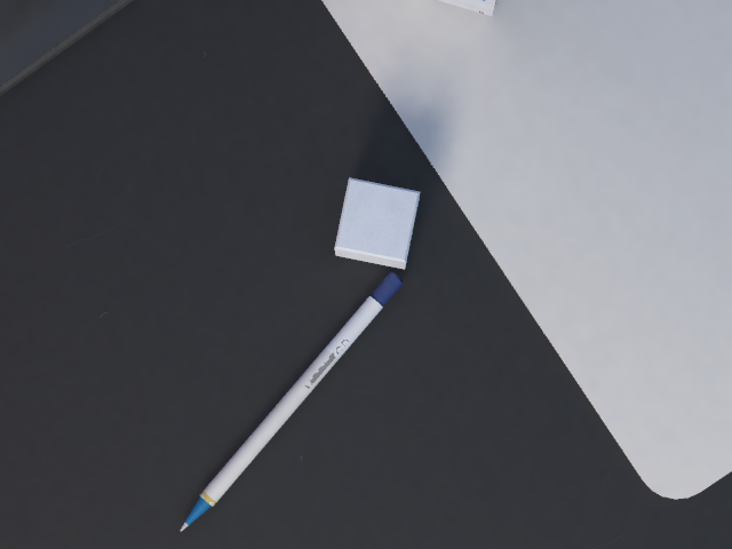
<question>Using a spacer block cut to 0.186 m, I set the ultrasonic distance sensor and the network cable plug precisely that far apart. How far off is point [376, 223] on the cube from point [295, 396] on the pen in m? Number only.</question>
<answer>0.077</answer>
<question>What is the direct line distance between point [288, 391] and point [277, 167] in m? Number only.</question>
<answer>0.091</answer>
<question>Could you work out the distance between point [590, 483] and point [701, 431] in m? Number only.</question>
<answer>0.049</answer>
